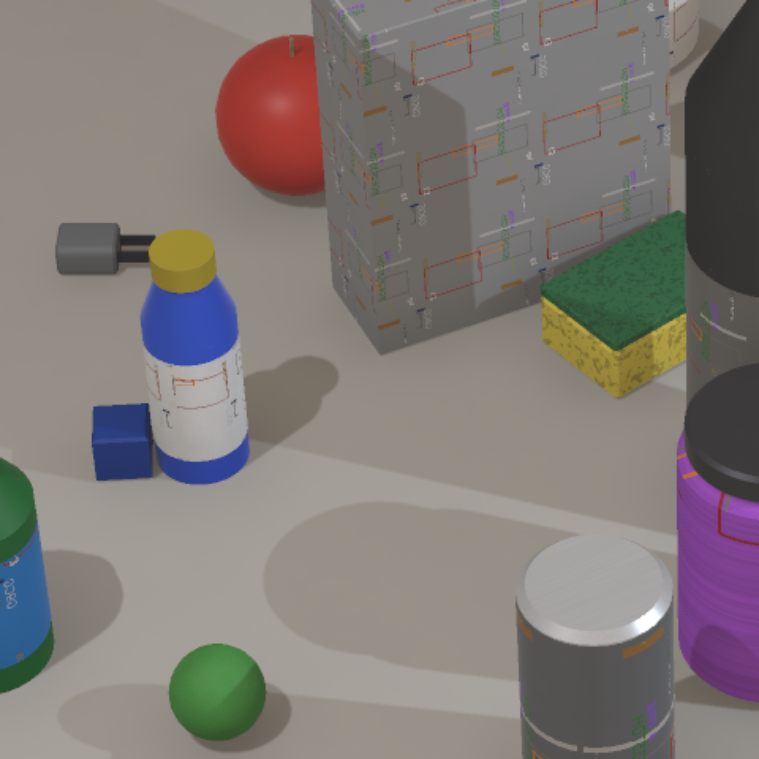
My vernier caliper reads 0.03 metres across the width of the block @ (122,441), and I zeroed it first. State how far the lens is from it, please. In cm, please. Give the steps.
Real size ≈ 3.0 cm, as given
Edges: (92, 443), (152, 440)
Apparent size = √((152 − 92)² + (443 − 440)²) = 60 px
Focal length ≈ 4410 px
Distance = focal length × real size / apparent size = 4410 × 3.0 / 60 = 220.5 cm
